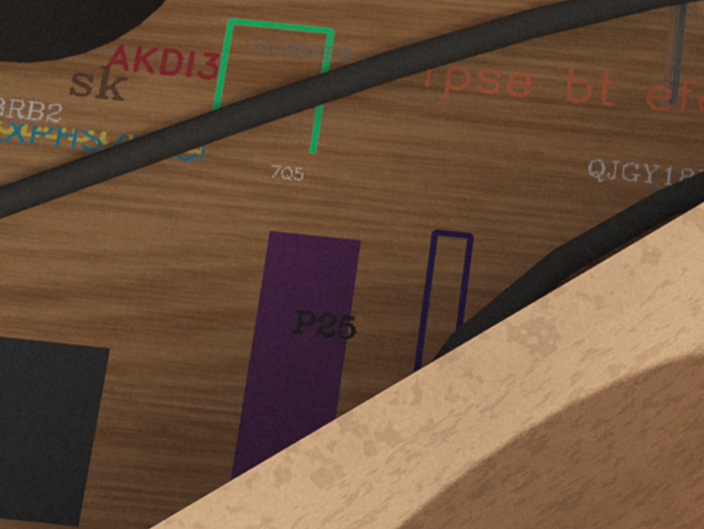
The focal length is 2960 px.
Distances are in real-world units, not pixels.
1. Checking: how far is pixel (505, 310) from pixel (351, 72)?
65 millimetres
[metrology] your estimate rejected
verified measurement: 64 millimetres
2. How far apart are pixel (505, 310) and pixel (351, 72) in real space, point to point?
64 millimetres
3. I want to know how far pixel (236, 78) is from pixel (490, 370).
223 millimetres
